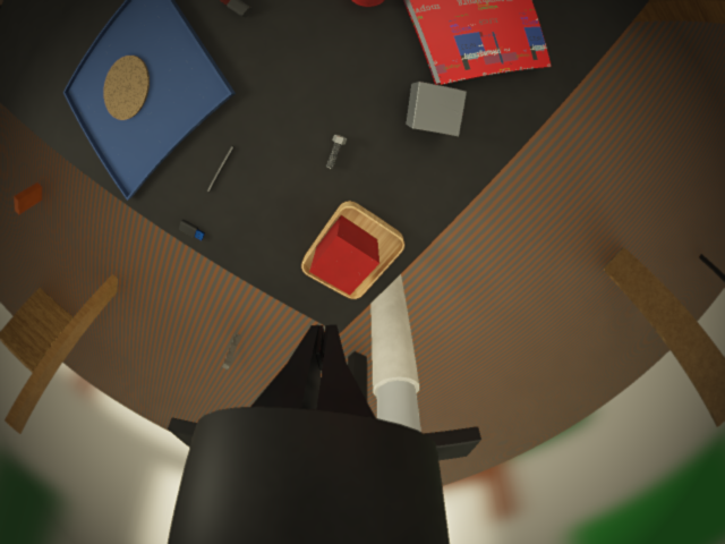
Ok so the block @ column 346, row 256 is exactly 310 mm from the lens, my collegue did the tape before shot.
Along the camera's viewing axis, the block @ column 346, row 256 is 310 mm out.
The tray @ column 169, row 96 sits 248 mm from the camera.
